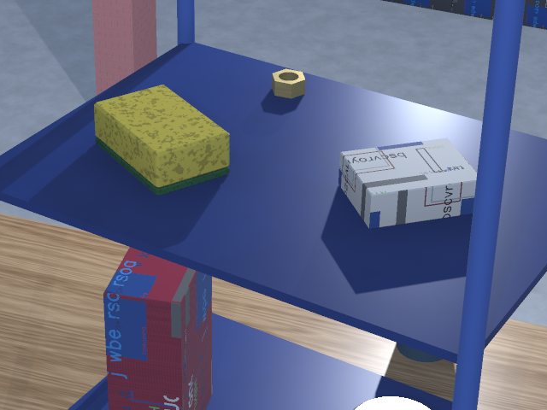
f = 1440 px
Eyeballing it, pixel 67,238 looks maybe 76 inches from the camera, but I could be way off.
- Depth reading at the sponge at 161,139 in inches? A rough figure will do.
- About 42 inches.
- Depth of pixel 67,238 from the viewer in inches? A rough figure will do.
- About 61 inches.
